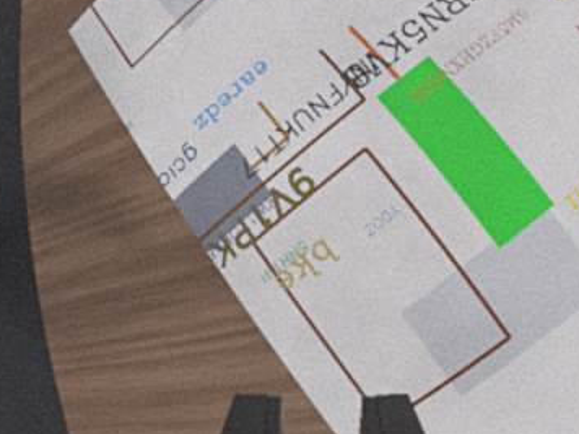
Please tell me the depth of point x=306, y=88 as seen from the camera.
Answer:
15.5 centimetres
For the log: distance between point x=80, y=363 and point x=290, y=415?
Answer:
9 centimetres
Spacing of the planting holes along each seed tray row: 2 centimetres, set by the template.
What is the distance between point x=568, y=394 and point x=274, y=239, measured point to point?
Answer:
10.3 centimetres
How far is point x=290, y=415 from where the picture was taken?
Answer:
14.9 centimetres
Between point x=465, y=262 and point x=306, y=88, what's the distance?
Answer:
7.4 centimetres
